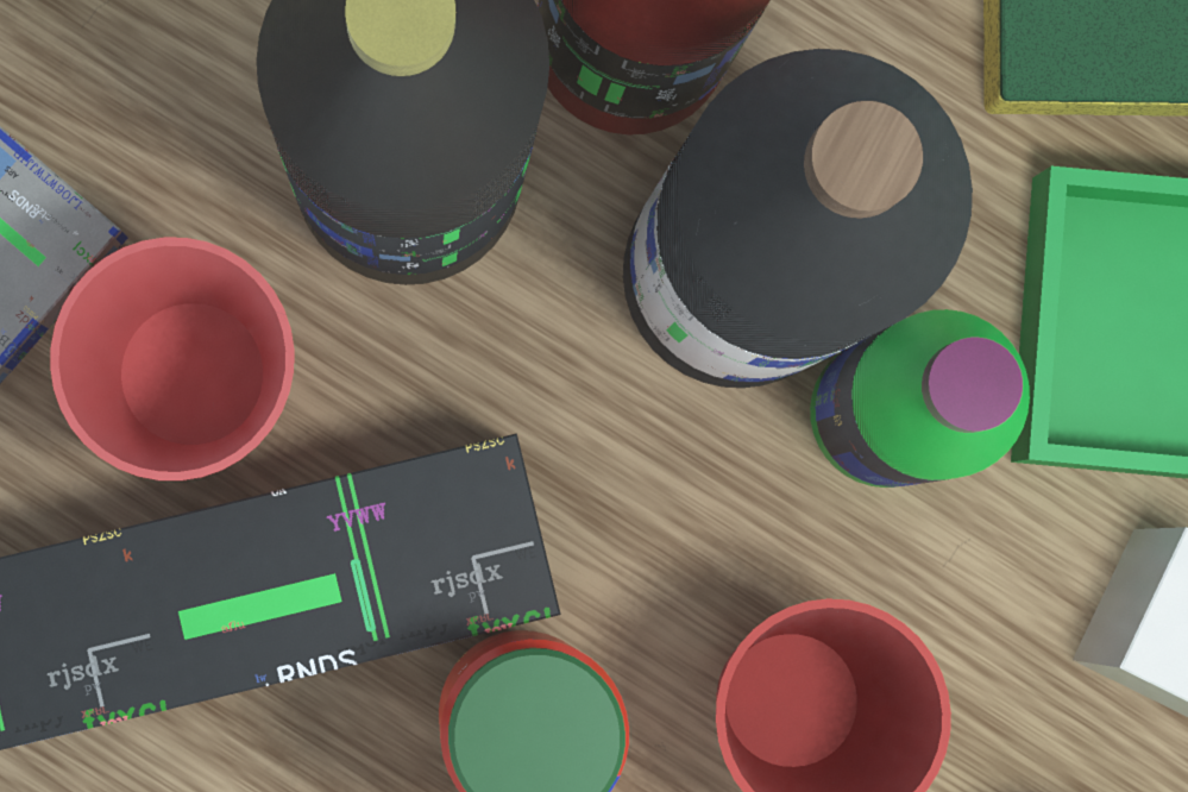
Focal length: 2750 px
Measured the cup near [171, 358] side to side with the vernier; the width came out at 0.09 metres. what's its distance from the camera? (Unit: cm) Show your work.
Physical span ≈ 9.0 cm (given)
Opposite edges: (50, 359), (293, 359)
Apparent span = 293 − 50 = 243 px
Depth = focal length × physical span ÷ apparent span = 2750 × 9.0 ÷ 243 = 101.9 cm
